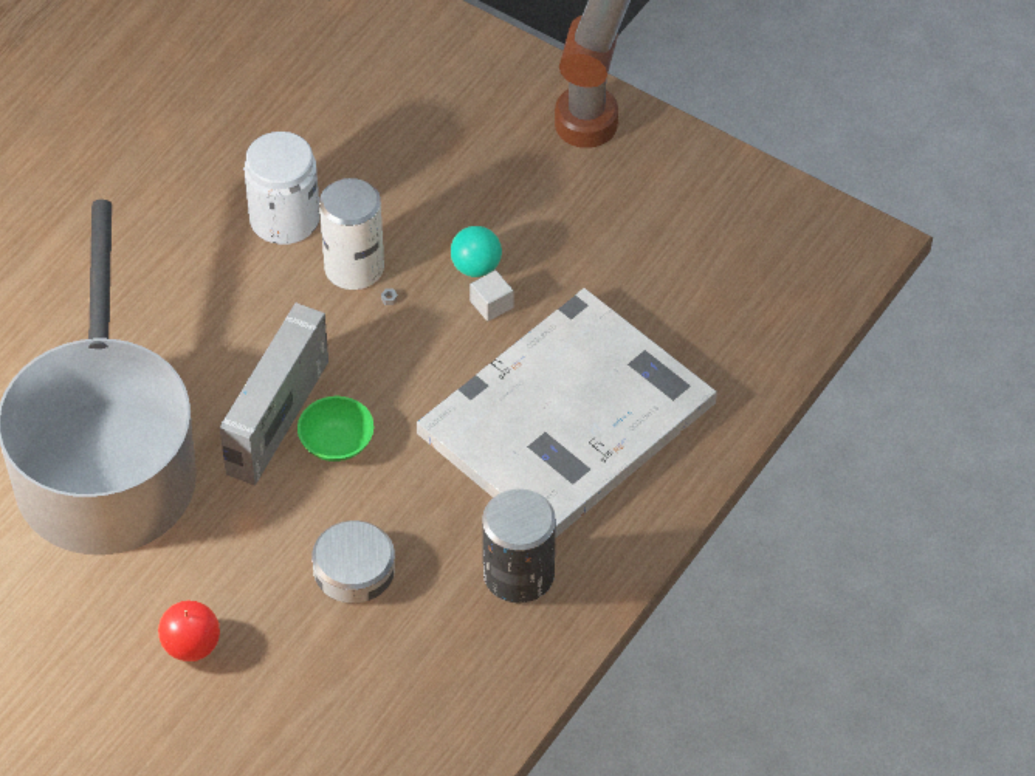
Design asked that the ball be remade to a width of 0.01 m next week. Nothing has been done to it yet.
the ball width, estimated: 0.05 m
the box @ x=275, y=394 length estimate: 0.2 m
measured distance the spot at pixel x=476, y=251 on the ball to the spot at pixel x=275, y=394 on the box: 0.31 m
